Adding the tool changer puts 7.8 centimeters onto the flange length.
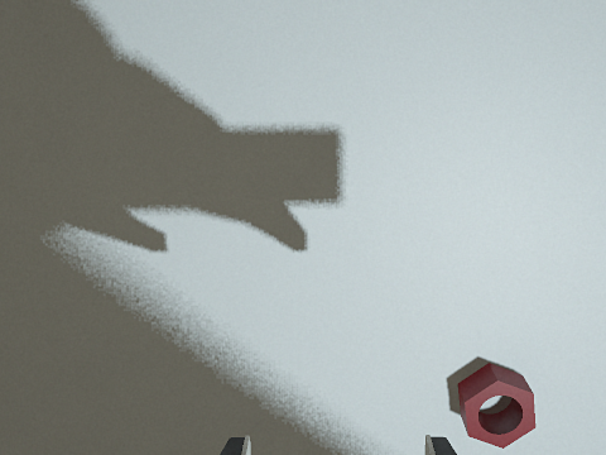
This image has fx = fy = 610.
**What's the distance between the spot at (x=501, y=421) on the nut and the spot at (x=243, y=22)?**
17.7 centimeters.

